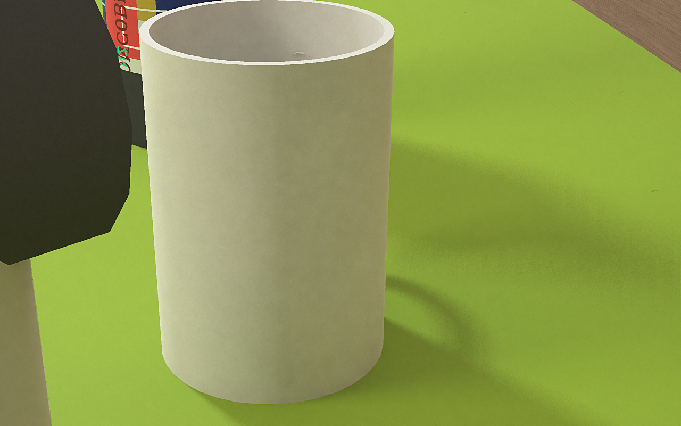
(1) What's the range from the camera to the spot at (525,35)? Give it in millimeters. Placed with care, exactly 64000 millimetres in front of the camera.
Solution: 64000 millimetres can't be right. It looks like about 738 millimetres.
